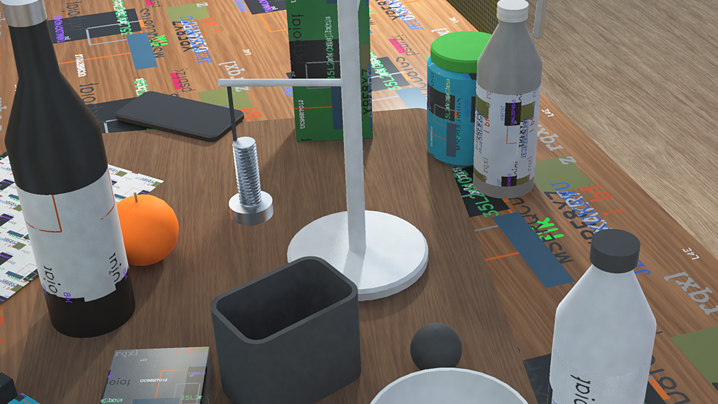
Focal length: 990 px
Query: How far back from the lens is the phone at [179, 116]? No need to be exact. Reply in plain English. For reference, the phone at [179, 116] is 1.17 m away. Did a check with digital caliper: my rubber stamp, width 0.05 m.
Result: Depth: 1.17 m.
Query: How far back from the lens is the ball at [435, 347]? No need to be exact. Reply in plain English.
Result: It's 0.77 m away.
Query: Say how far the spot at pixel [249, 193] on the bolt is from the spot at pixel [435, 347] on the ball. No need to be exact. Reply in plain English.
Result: 0.2 m
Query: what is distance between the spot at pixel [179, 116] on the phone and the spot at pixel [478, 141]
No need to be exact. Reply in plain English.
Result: 0.38 m
